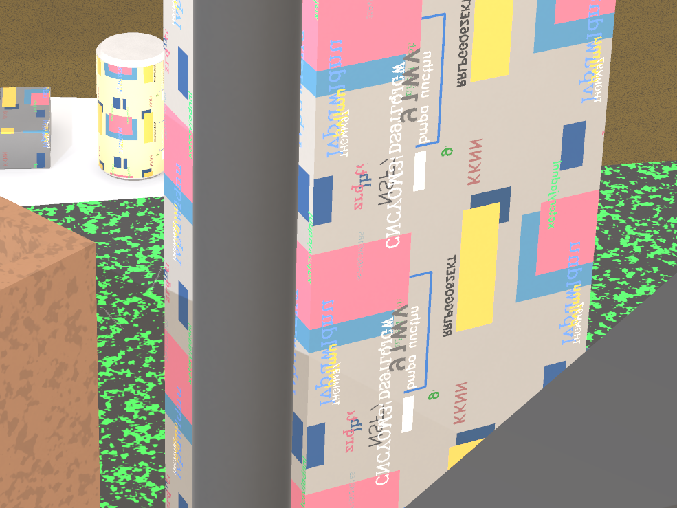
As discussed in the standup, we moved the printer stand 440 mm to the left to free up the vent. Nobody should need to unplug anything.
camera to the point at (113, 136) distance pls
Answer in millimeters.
The distance between the lens and the point at (113, 136) is 2488 mm.
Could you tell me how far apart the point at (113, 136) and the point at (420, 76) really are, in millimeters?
The segment joining the point at (113, 136) and the point at (420, 76) has a length of 1965 mm.
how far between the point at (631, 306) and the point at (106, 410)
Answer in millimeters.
The direct distance between the point at (631, 306) and the point at (106, 410) works out to 162 mm.
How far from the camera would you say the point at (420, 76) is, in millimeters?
Relative to the camera, the point at (420, 76) sits at a depth of 537 mm.
